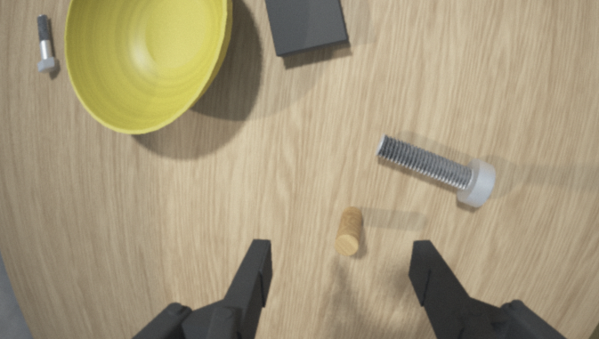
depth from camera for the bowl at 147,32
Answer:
The bowl at 147,32 sits about 28.9 cm away.
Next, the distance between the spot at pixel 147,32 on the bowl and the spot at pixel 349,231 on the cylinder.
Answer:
26.8 cm
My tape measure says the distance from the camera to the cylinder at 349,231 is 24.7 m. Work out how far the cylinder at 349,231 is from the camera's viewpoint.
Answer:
Roughly 24.7 cm. The 24.7 m figure must have the wrong number or unit.
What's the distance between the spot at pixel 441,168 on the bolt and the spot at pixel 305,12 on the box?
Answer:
Roughly 16 cm.
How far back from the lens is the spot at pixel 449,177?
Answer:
24.1 cm, roughly.
